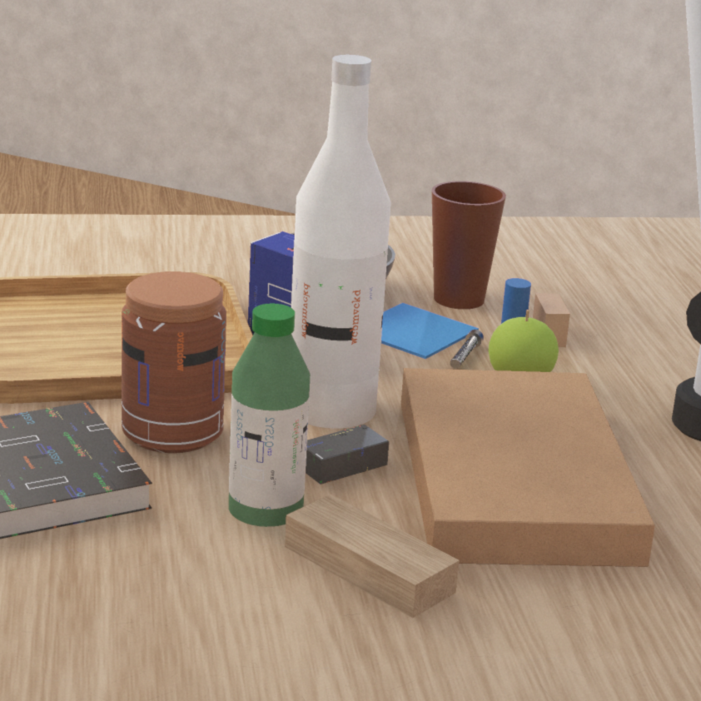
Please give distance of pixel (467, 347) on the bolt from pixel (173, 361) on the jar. ~0.336 meters.
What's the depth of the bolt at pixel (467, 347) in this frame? ~1.437 meters.
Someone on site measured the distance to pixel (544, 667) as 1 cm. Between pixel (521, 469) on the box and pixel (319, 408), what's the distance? ~0.198 meters.
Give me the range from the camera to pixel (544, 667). Roughly 1.01 meters. The 1 cm figure must have the wrong number or unit.
